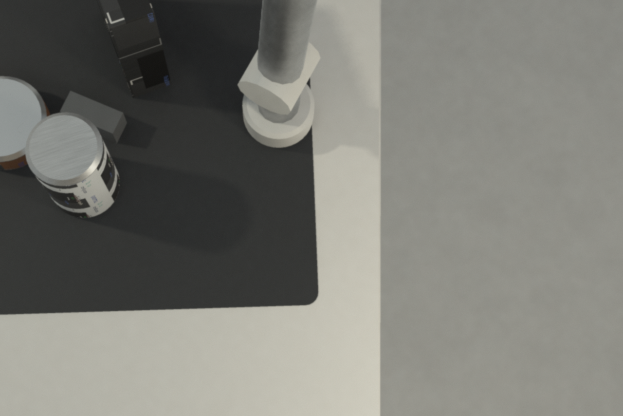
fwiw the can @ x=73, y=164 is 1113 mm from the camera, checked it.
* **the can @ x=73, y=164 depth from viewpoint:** 1113 mm
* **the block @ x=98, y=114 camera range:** 1237 mm
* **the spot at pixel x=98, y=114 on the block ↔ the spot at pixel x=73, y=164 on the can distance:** 138 mm
